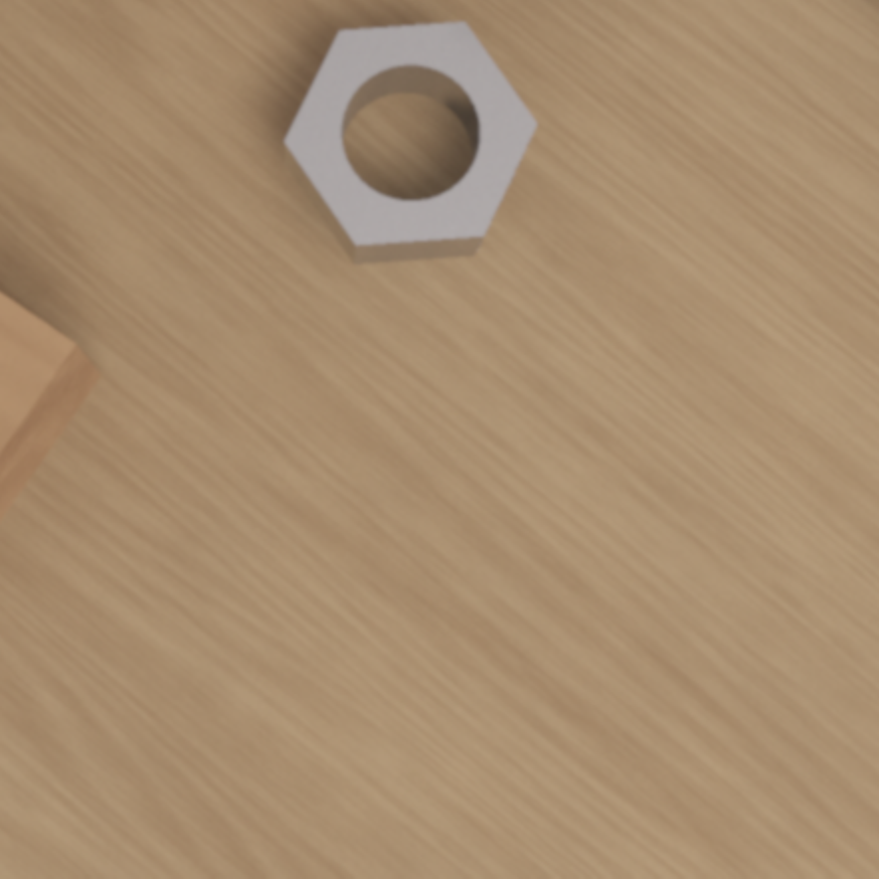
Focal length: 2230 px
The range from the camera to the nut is 40 cm.
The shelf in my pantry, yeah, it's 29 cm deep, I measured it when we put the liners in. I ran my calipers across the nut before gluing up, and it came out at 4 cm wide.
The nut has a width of 4 cm.
